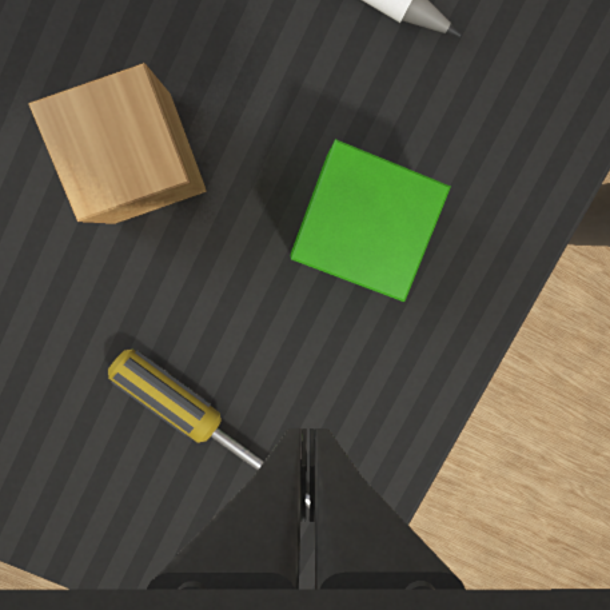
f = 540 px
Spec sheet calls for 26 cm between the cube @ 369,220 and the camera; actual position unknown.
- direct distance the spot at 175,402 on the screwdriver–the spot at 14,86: 17.7 cm.
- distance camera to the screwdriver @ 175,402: 27.8 cm.
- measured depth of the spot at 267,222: 28.7 cm.
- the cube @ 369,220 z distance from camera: 23.4 cm.
